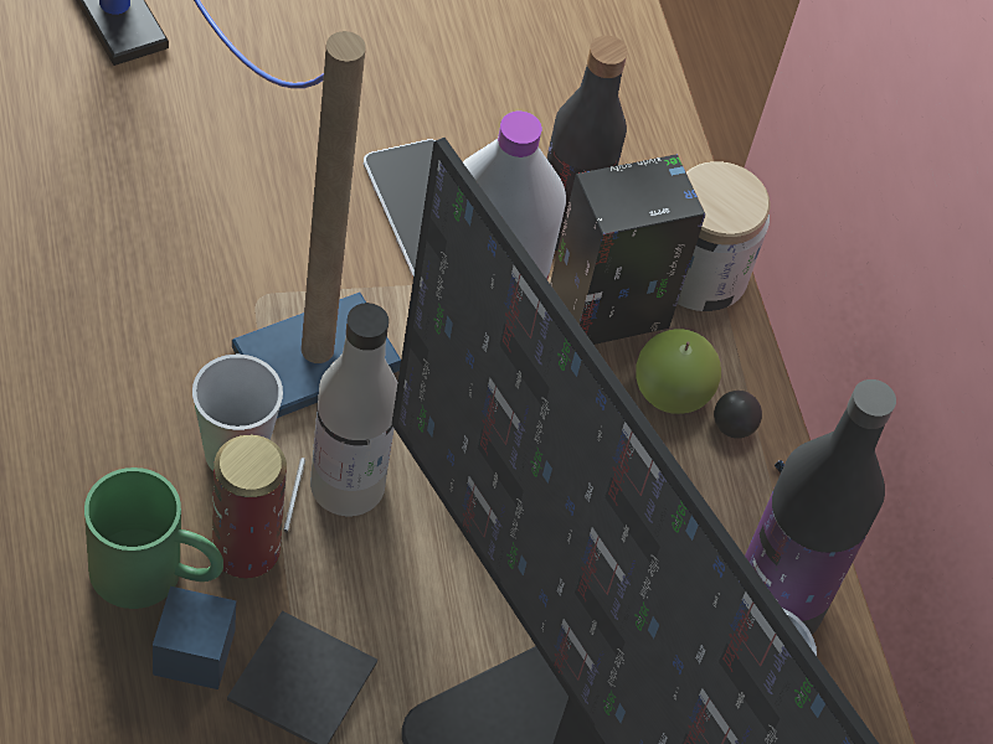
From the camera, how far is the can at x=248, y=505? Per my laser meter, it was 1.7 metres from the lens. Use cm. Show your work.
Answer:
Distance from the camera ≈ 170.0 cm (given)
There's nothing to calculate: the depth is 170.0 cm.
